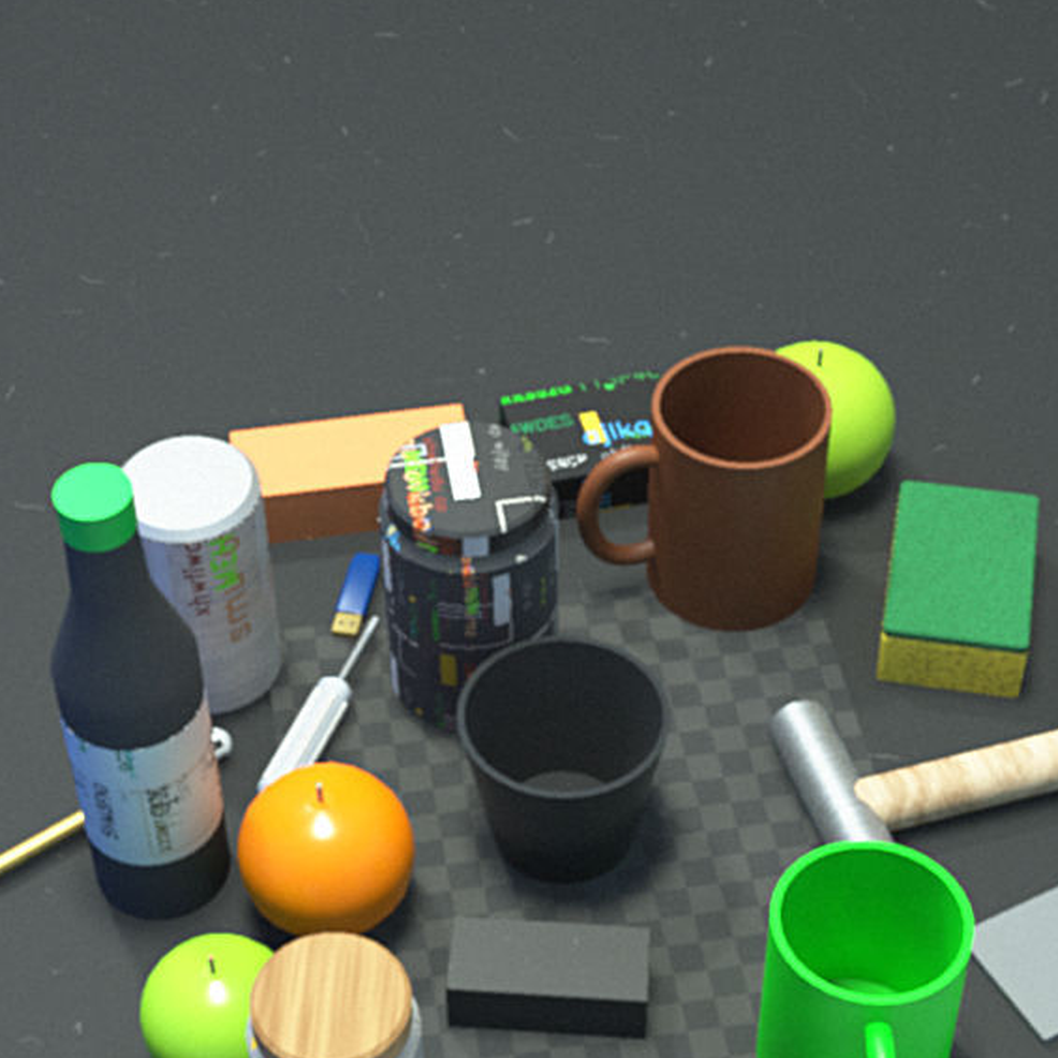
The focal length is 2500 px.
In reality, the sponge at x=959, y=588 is 6.4cm wide.
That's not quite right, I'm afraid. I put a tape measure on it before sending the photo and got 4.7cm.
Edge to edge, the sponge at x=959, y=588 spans 4.7cm.
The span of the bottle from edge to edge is 4.3cm.
